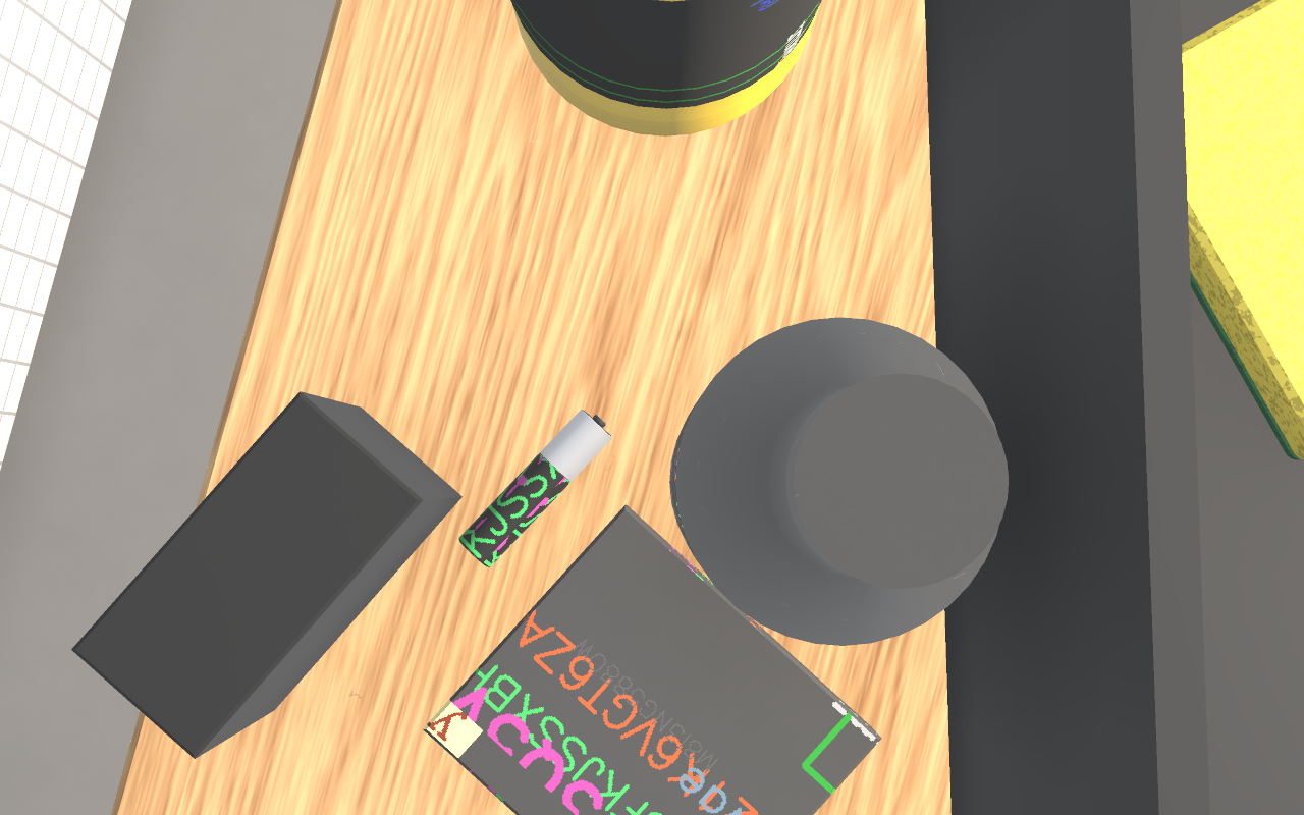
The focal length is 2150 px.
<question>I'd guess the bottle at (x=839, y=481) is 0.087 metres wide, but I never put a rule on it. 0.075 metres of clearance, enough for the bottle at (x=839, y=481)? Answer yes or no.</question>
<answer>yes</answer>
